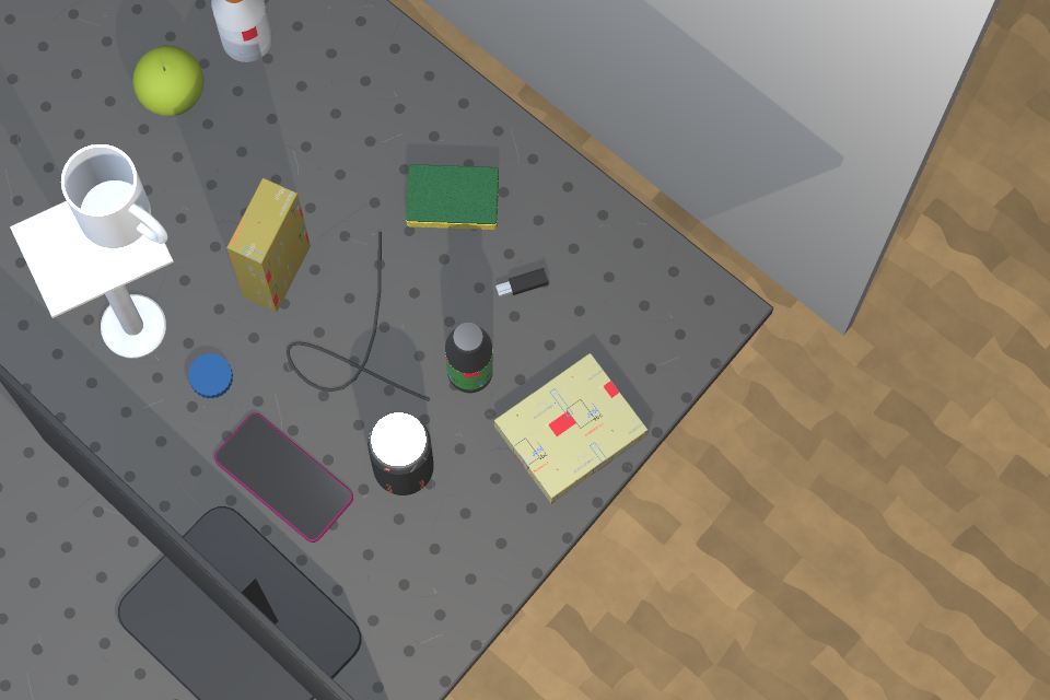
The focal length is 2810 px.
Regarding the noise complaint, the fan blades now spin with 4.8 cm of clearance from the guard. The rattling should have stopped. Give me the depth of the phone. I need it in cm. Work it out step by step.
True size ~ 14.5 cm
Edge pixels: (232, 434), (335, 520)
Size in the image = sqrt((335 - 232)**2 + (520 - 434)**2) = 134 px
Distance = focal length * true size / size in the image = 2810 * 14.5 / 134 = 304.1 cm
